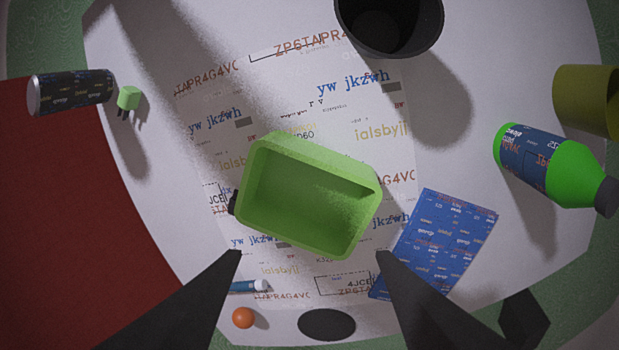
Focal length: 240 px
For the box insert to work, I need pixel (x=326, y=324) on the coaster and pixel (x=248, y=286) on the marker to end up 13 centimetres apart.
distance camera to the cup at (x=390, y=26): 19.6 centimetres
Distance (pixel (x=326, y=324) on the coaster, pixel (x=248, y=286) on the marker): 14.6 centimetres
